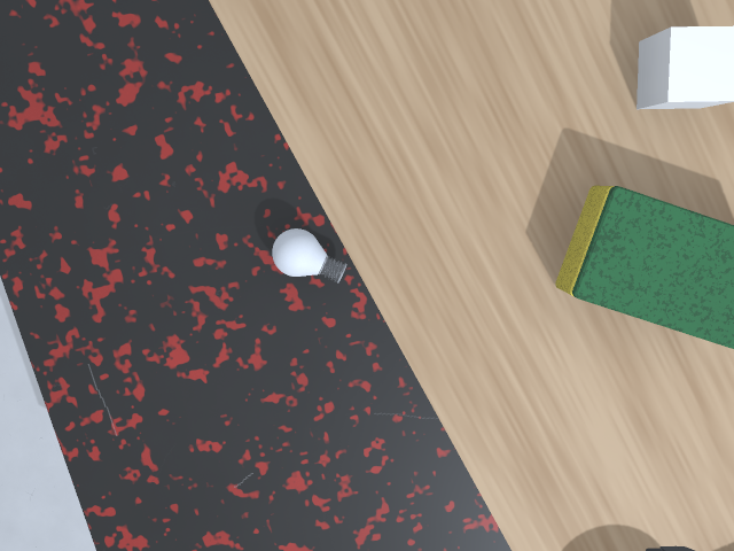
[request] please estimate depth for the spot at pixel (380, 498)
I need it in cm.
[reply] 39.7 centimetres
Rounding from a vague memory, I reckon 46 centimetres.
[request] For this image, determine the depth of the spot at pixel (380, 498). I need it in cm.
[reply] 39.7 centimetres
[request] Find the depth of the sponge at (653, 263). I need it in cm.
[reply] 34.6 centimetres
